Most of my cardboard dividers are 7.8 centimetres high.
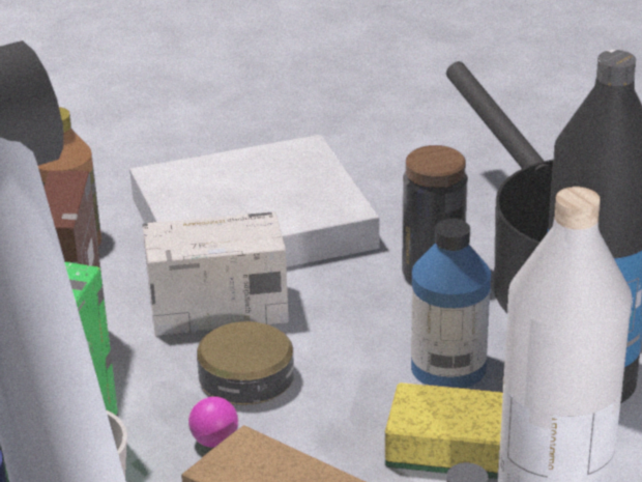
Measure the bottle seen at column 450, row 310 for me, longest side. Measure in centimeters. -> 15
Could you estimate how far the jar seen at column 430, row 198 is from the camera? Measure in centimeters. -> 164
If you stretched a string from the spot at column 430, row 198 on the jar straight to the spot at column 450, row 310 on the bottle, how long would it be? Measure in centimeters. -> 16
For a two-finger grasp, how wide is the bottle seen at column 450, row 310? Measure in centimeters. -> 7
